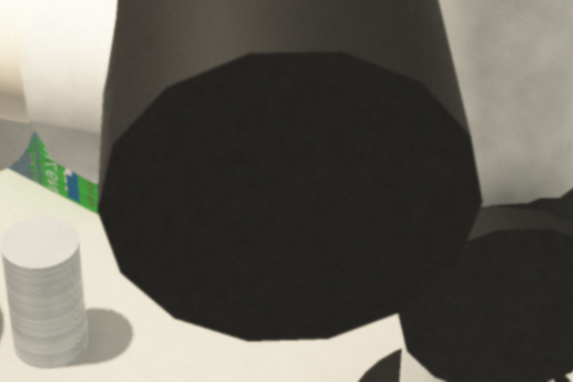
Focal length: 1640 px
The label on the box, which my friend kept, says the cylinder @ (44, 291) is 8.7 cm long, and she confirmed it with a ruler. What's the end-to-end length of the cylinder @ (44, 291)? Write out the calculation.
Real span = 8.7 cm (your figure)
Answer: 8.7 cm
